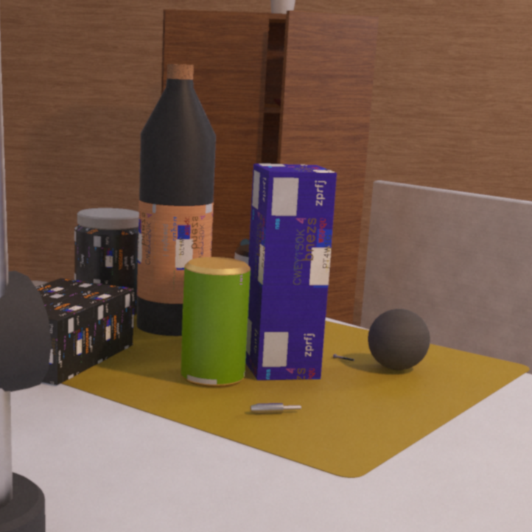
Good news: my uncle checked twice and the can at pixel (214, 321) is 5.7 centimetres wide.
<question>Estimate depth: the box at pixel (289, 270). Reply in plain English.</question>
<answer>The z-distance from the camera to the box at pixel (289, 270) is 84.3 centimetres.</answer>
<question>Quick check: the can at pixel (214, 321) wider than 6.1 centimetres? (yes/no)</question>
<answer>No</answer>
